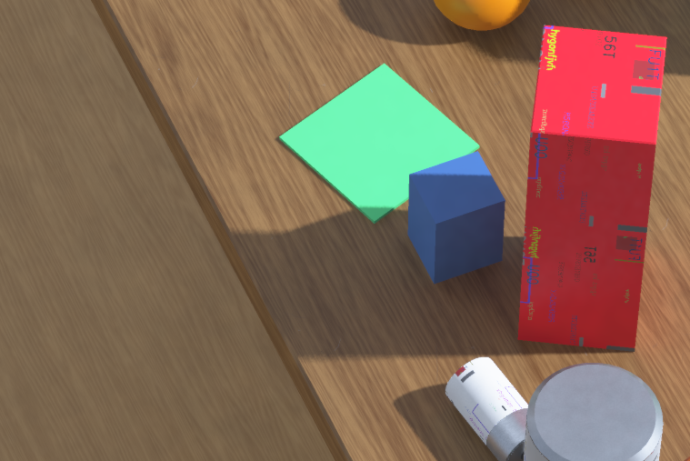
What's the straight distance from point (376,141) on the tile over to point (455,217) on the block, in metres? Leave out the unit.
0.12
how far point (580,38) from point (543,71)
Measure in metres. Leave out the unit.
0.03
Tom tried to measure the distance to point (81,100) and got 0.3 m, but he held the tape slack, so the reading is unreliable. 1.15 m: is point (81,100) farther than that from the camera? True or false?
true
